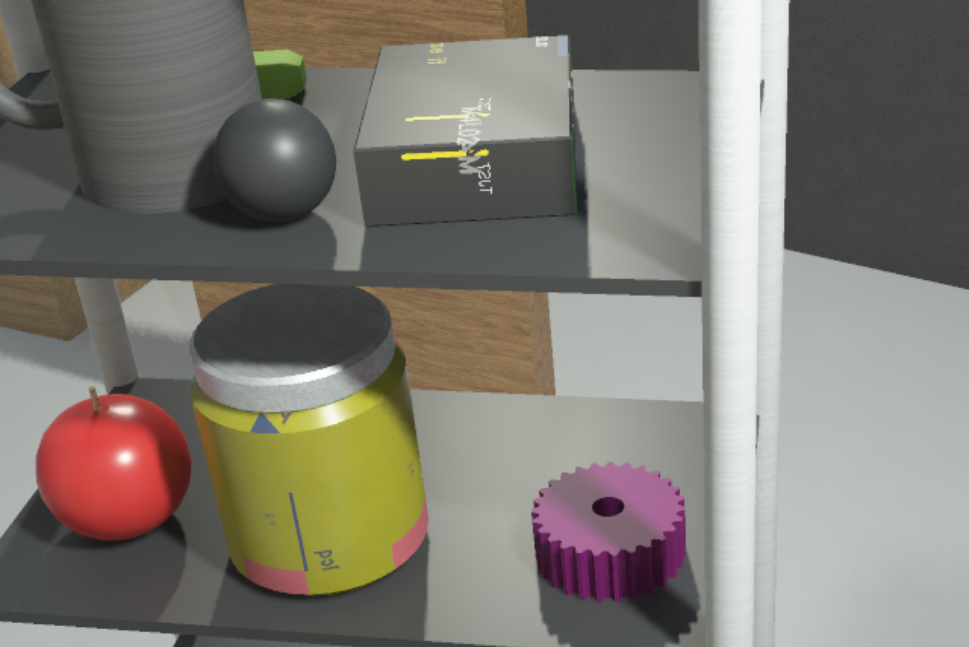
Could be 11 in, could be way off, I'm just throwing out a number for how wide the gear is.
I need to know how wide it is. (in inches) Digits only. 2.3
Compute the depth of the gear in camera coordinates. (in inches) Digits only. 22.7
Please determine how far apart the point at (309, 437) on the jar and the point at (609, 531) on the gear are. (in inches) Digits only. 4.6
